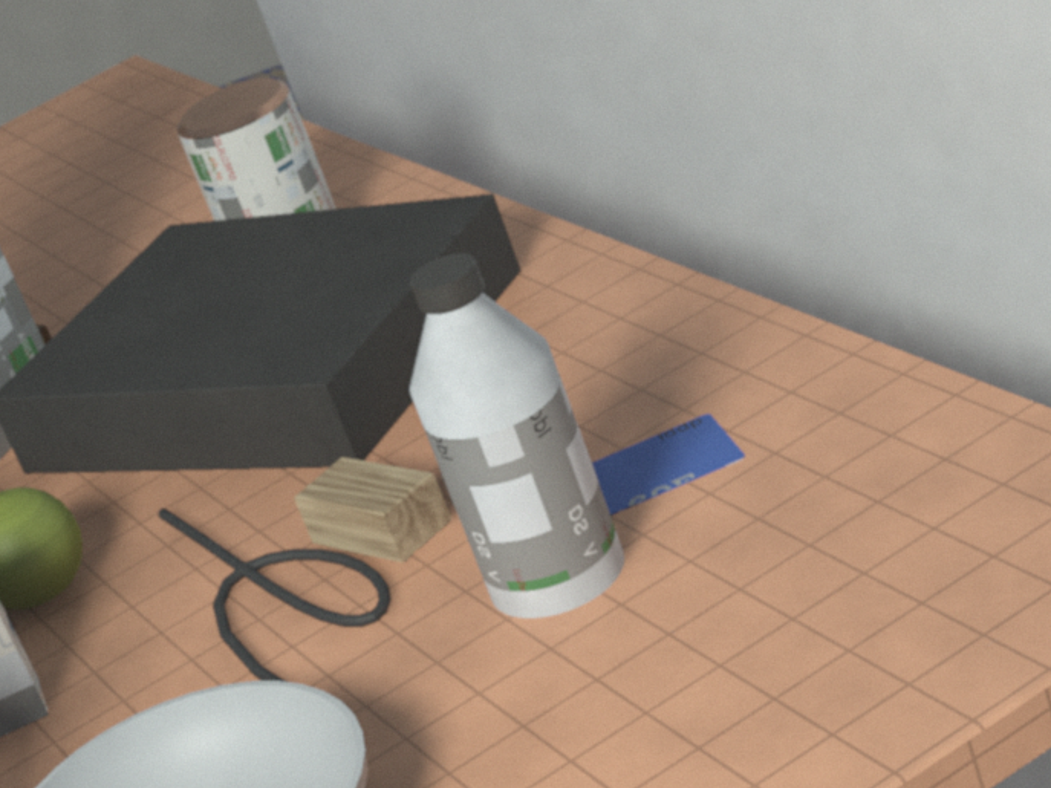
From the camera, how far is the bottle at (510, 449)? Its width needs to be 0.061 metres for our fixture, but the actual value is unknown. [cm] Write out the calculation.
True size ≈ 6.4 cm
Edge pixels: (436, 460), (572, 408)
Size in the image = √((572 − 436)² + (460 − 408)²) = 146 px
Focal length ≈ 2540 px
Distance = focal length × true size / size in the image = 2540 × 6.4 / 146 = 111.3 cm
